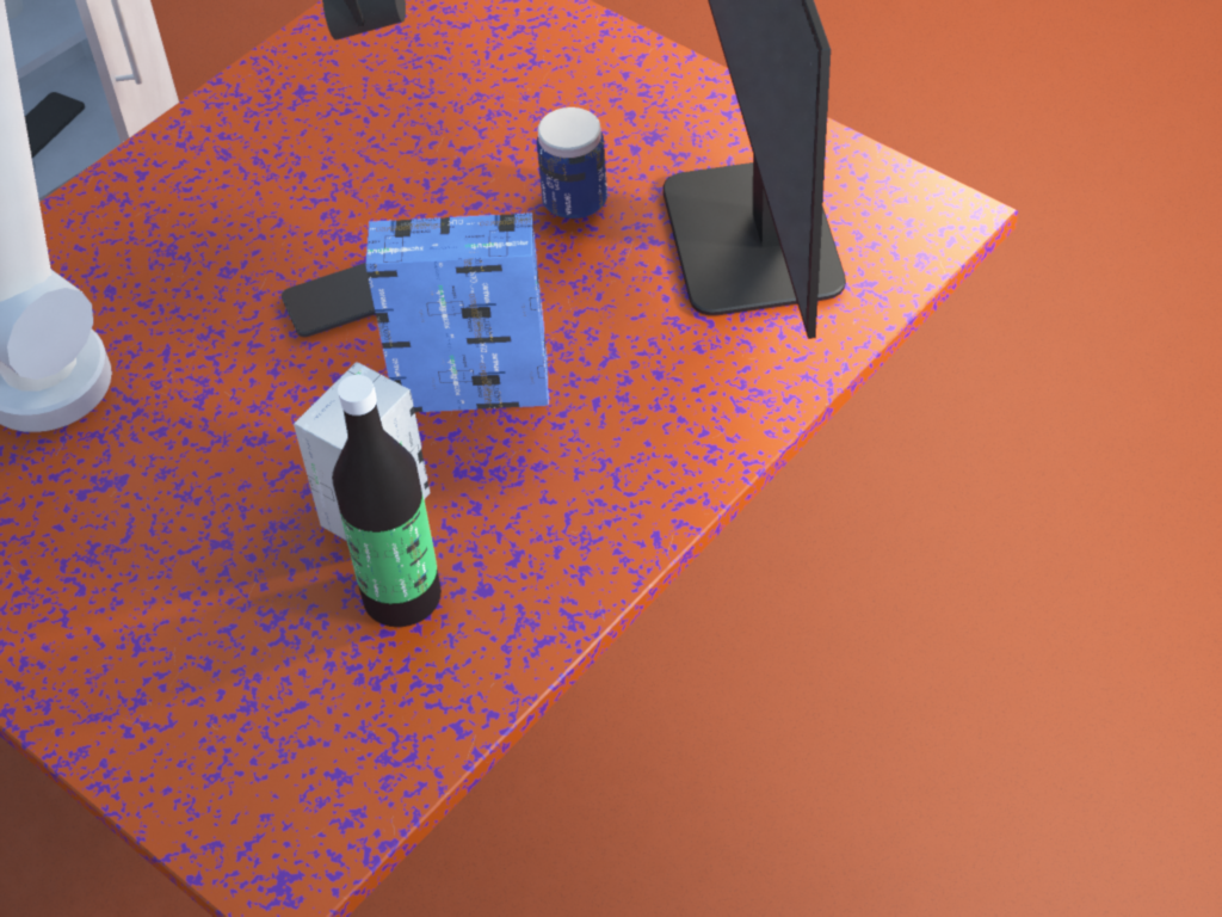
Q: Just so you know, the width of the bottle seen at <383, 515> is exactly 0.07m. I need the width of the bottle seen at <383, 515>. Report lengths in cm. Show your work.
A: Actual size ≈ 7.0 cm, as given
So the width is 7.0 cm.
